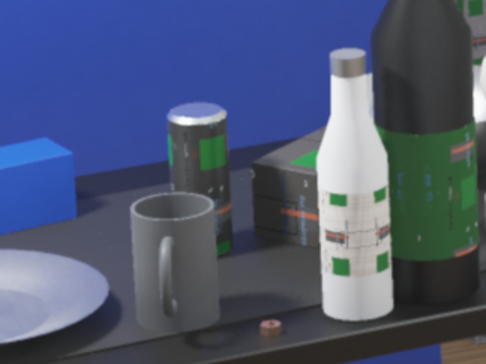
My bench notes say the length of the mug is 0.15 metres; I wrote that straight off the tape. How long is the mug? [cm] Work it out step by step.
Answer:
Physical size ≈ 15.0 cm (as stated)
So the length is 15.0 cm.
